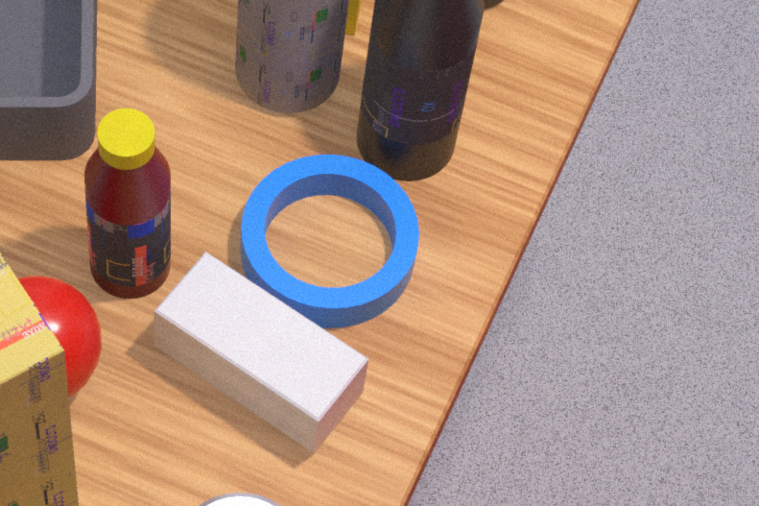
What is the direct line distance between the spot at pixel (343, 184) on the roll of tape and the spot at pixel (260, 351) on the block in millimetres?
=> 139
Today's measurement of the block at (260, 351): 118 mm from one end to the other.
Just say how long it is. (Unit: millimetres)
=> 118
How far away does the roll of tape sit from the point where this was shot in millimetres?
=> 1276
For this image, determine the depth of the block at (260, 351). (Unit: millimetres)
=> 1187
